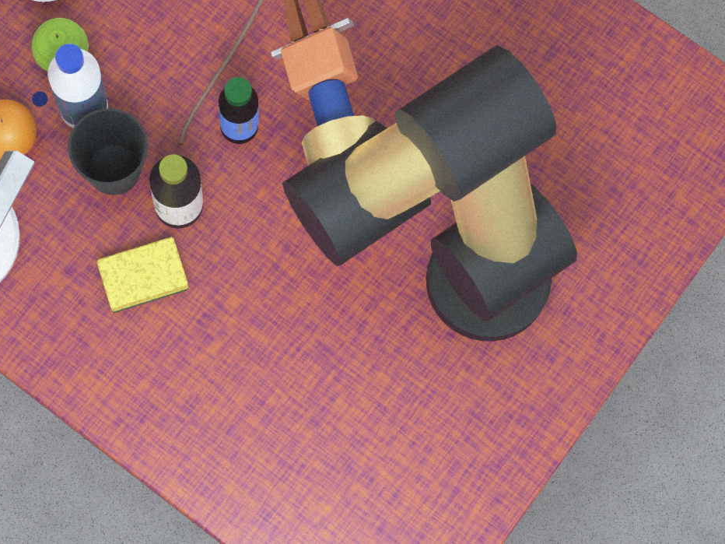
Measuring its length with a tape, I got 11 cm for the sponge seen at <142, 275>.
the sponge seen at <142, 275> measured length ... 11 cm
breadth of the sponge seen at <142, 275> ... 8 cm
